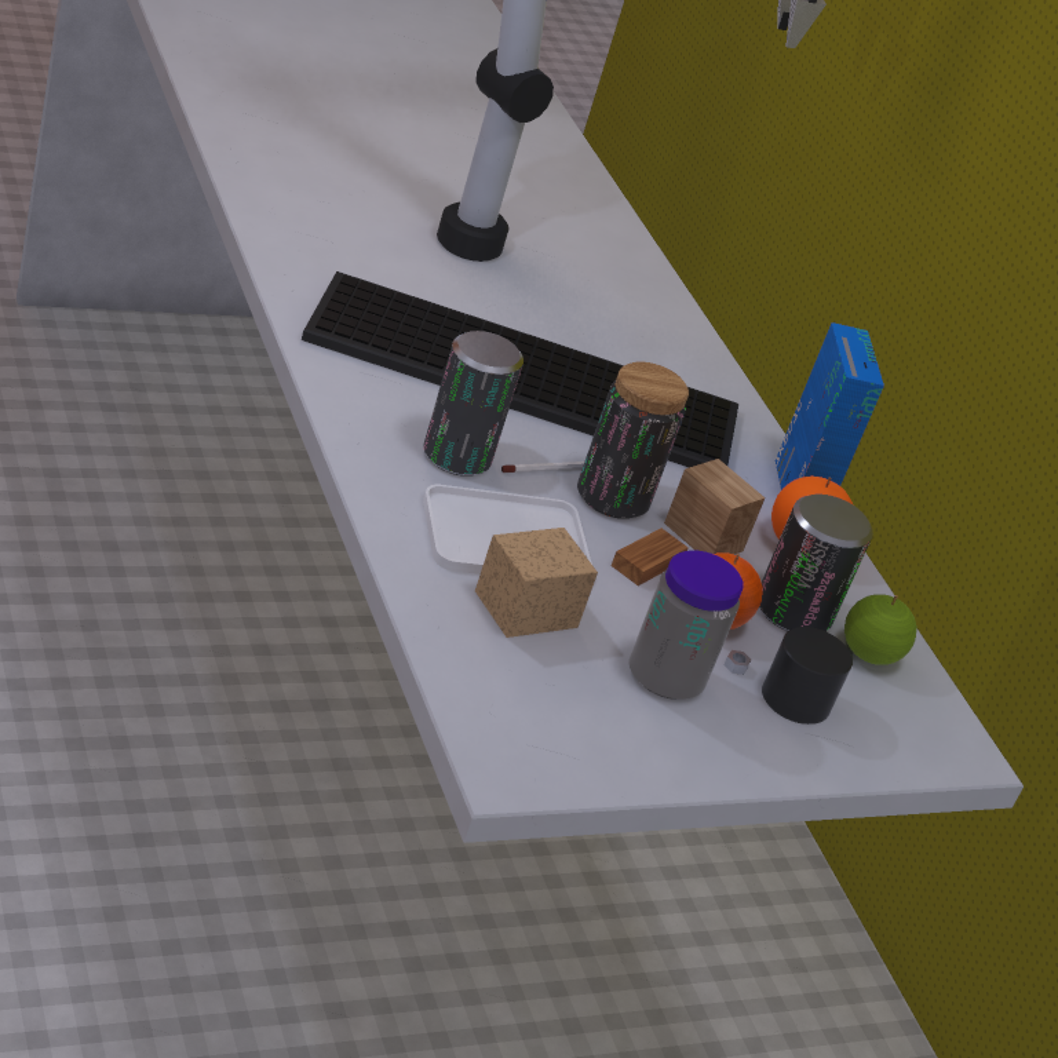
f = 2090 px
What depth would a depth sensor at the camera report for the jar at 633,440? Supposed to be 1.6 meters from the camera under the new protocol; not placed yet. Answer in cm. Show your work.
Actual size ~ 14.7 cm
Edges: (605, 514), (660, 365)
Size in the image = sqrt((660 - 605)**2 + (514 - 365)**2) = 159 px
Depth = focal length * actual size / size in the image = 2090 * 14.7 / 159 = 193.2 cm
